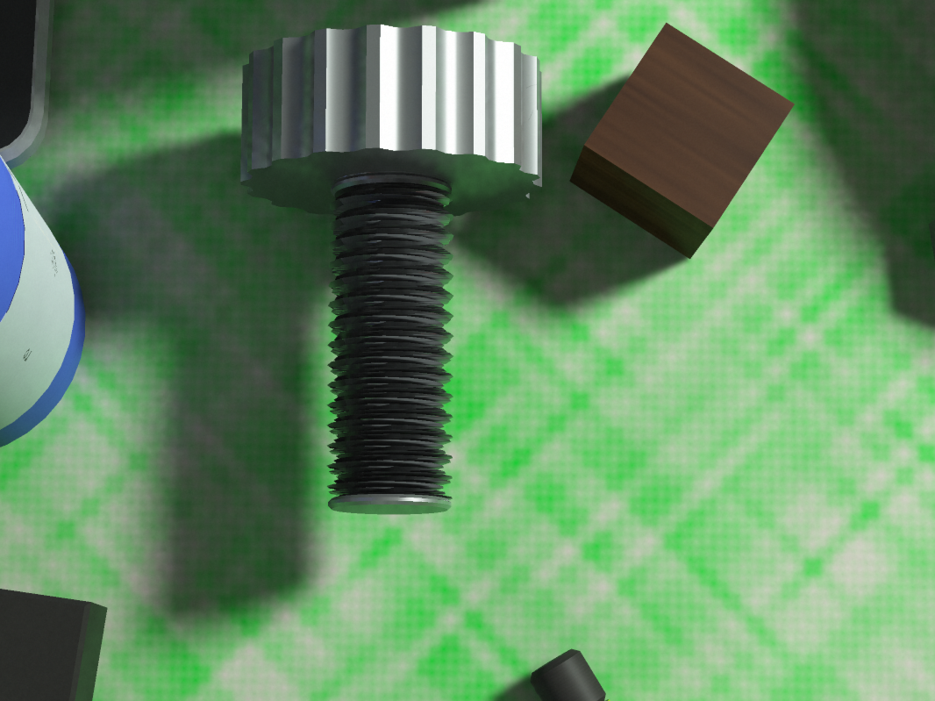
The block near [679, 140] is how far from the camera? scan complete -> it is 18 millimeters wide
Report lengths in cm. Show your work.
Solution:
Real span = 1.8 cm (as stated)
Edges: (615, 99), (742, 182)
Span in the image = sqrt((742 - 615)^2 + (182 - 99)^2) = 152 px
Focal length: about 2140 px
Distance = focal length * real span / span in the image = 2140 * 1.8 / 152 = 25.3 cm
